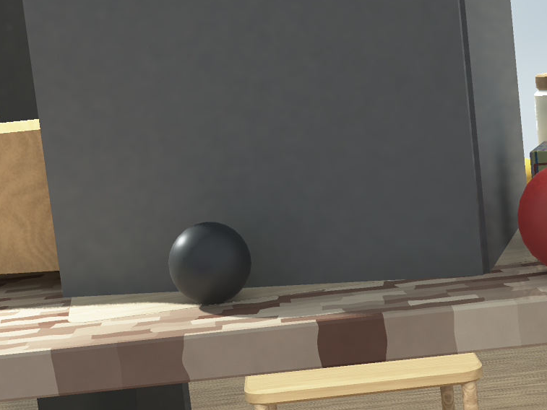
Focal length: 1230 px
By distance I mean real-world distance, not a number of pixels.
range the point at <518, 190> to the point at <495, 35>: 0.15 metres
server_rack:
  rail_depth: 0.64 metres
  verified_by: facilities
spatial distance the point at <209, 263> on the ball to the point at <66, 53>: 0.21 metres
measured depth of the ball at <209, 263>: 0.82 metres
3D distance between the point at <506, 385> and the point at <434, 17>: 3.01 metres
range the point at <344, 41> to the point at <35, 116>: 2.76 metres
